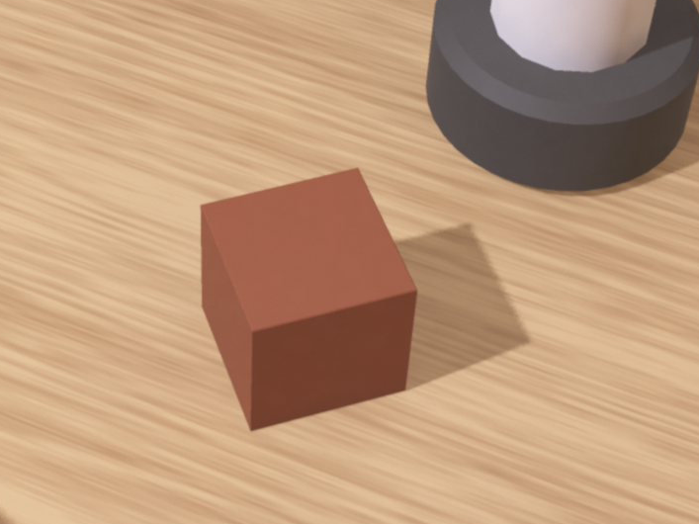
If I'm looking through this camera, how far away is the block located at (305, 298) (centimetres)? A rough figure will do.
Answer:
47 centimeters
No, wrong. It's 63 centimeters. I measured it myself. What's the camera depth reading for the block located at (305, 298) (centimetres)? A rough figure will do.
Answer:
63 centimeters
